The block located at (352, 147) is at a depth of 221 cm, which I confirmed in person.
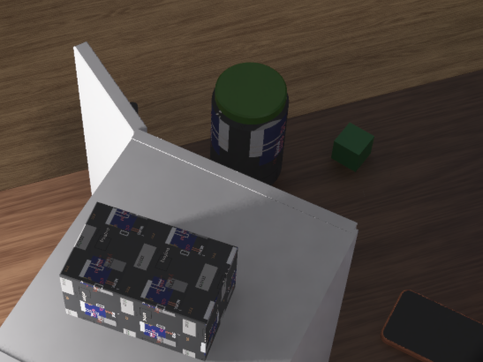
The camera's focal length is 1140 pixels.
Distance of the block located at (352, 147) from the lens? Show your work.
Depth = 221.0 cm (given)
Answer: 221.0 cm
